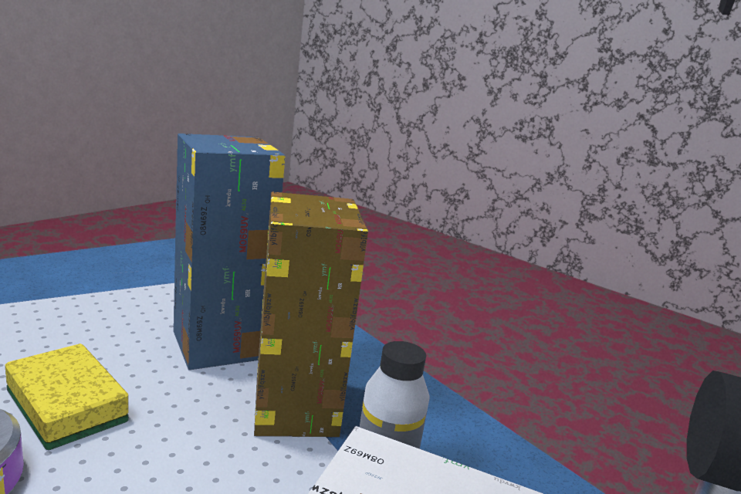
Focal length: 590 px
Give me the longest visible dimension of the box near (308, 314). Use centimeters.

18.8 centimetres

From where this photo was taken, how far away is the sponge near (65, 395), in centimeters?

42.7 centimetres

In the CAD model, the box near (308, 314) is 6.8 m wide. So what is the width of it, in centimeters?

About 6.8 centimetres, going by the photo. Is 6.8 m a typo?

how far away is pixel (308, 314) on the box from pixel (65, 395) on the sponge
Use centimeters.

18.7 centimetres

